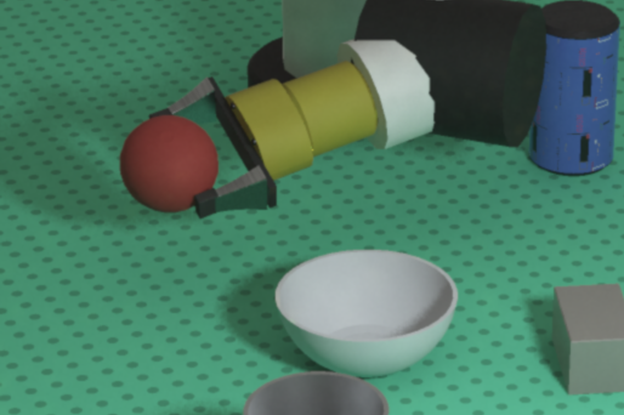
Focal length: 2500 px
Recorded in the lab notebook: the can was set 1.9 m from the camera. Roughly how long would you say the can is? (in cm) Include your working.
Depth ~ 190.0 cm, as given
Opposite edges: (570, 175), (578, 0)
Span in the image = sqrt((578 - 570)**2 + (175 - 0)**2) = 175 px
Physical span = depth * span in the image / focal length = 190.0 * 175 / 2500 = 13.3 cm
